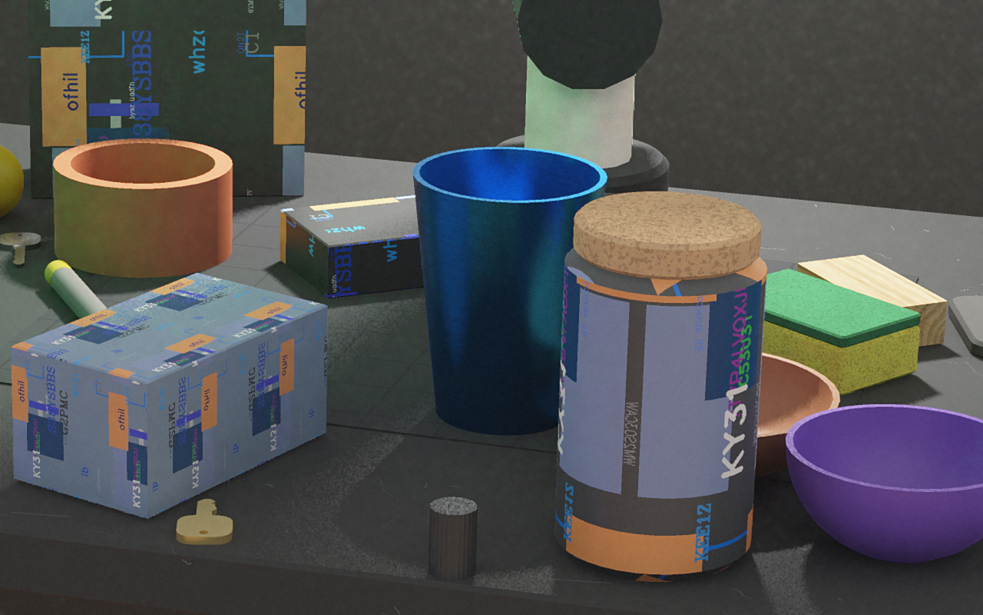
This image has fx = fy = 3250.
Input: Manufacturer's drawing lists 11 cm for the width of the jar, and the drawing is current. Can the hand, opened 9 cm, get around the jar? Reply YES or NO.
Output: NO
